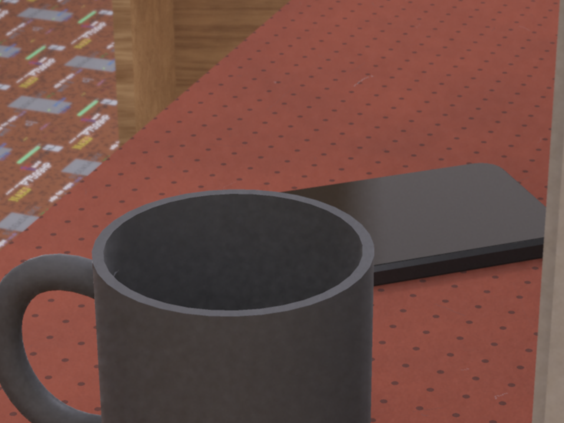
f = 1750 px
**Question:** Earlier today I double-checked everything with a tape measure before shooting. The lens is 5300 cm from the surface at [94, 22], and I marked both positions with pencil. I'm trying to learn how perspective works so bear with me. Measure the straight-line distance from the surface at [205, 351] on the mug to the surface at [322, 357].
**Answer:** 3 cm or so.

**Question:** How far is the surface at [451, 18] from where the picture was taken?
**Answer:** Looks like 87.4 cm.

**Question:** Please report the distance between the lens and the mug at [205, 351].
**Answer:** About 42.8 cm from the camera.

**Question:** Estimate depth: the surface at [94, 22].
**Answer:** That 5300 cm doesn't fit this picture. I'd estimate 322.4 cm.

